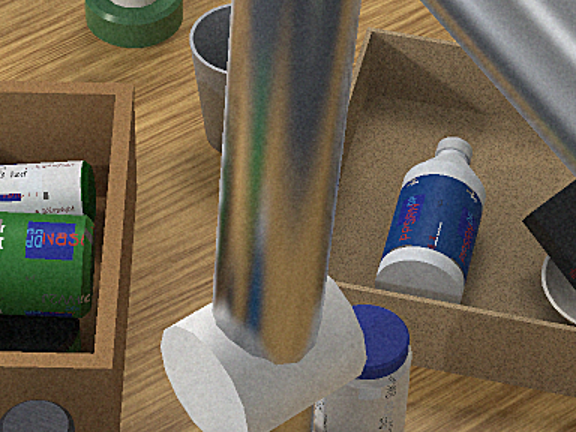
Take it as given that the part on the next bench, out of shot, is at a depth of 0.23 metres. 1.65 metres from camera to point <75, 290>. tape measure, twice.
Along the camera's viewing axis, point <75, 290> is 1.65 metres out.
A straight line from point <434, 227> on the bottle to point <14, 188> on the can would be 0.33 metres long.
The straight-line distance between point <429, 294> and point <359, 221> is 0.12 metres.
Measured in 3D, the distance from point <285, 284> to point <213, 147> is 0.51 metres.
